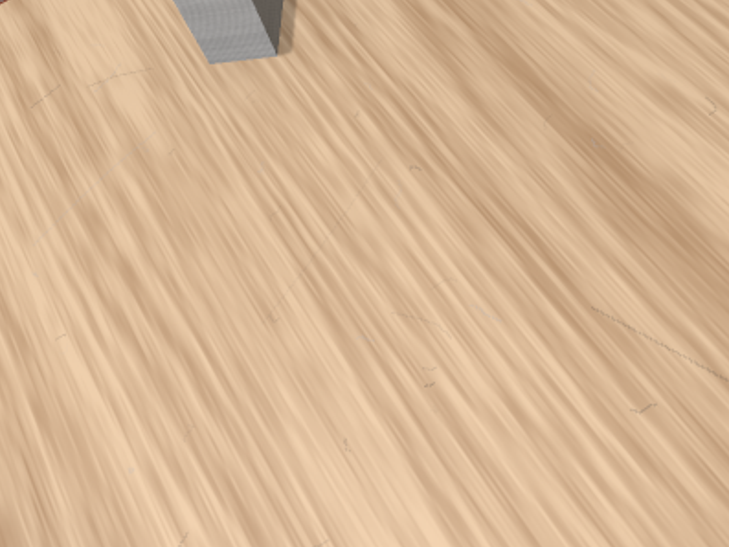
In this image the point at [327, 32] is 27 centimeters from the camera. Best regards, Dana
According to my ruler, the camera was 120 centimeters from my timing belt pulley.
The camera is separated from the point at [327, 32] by 27 centimeters.
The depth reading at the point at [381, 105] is 25.1 centimeters.
